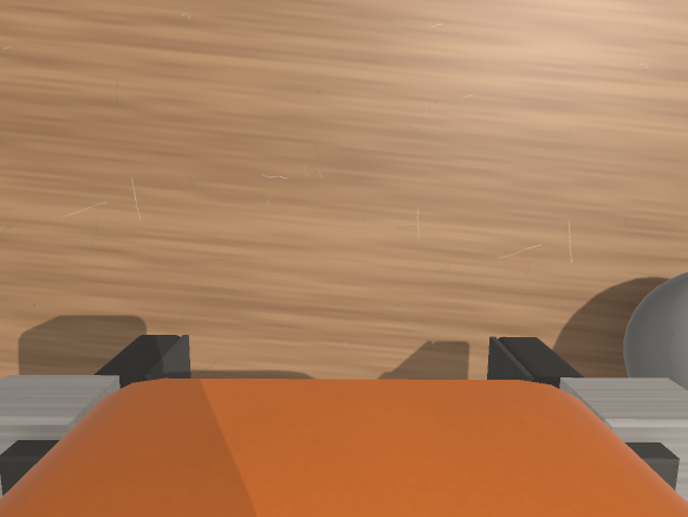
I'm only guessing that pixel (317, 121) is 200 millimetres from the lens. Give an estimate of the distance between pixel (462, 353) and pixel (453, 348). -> 4 millimetres
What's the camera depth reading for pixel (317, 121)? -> 162 millimetres
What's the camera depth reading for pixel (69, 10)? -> 155 millimetres
